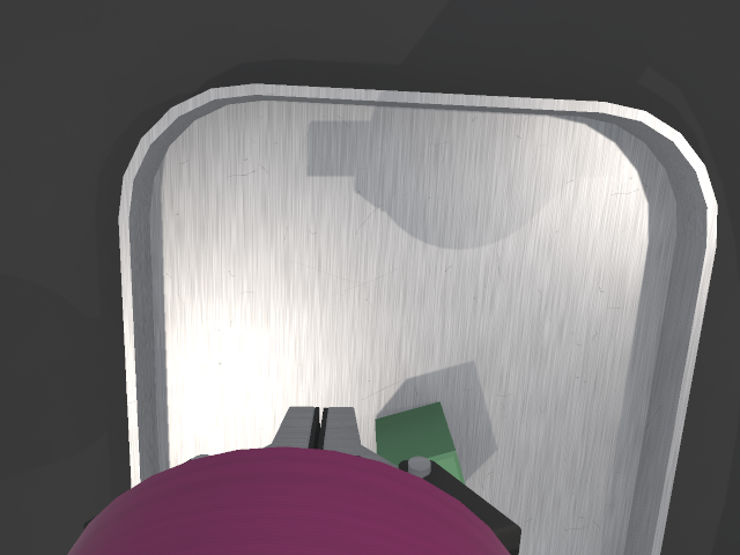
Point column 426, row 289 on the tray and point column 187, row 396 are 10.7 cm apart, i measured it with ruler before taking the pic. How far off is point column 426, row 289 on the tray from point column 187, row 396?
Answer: 10.7 cm.
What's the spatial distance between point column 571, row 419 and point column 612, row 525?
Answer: 5.5 cm.
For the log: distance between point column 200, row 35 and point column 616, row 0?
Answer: 15.2 cm.
